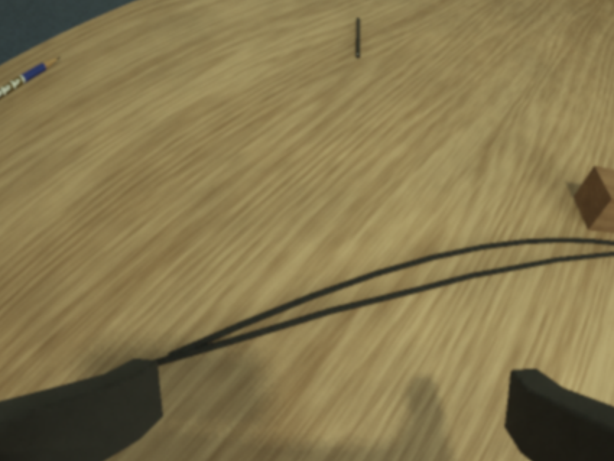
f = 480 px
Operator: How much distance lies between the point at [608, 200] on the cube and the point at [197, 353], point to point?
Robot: 23.3cm
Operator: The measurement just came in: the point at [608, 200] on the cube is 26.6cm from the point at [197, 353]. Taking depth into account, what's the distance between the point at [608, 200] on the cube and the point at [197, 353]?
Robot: 26.6cm
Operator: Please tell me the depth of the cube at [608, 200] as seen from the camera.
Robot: 26.9cm
